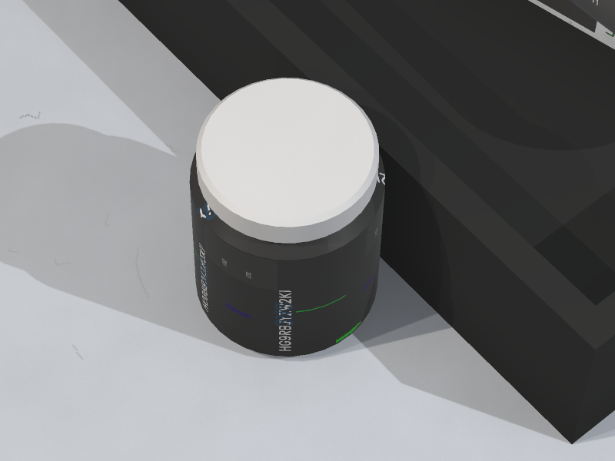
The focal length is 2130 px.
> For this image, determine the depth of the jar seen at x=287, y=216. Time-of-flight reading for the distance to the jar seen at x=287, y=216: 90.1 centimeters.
90.1 centimeters
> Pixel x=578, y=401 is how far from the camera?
93.9 centimeters
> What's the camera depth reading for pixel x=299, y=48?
98.5 centimeters
